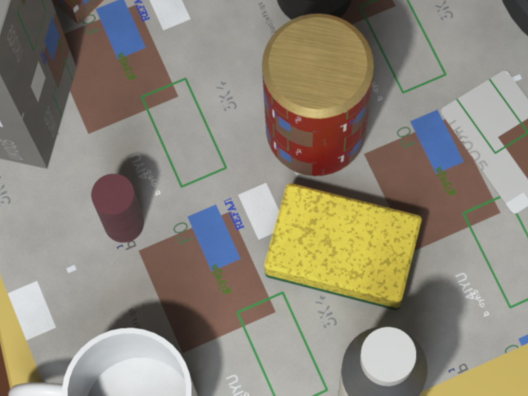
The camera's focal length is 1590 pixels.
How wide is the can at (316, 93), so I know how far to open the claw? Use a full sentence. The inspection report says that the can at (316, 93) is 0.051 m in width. The can at (316, 93) has a width of 0.051 m.
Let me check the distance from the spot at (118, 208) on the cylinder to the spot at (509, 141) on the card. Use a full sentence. Measured in 3D, the distance from the spot at (118, 208) on the cylinder to the spot at (509, 141) on the card is 0.215 m.
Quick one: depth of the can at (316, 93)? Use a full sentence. The camera depth at the can at (316, 93) is 0.751 m.
